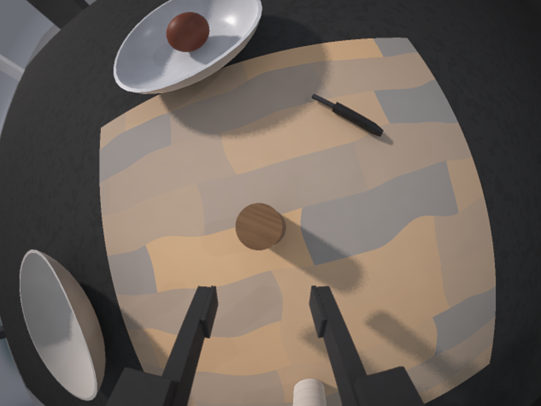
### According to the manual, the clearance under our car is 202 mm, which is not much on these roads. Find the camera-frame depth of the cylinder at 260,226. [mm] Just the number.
107

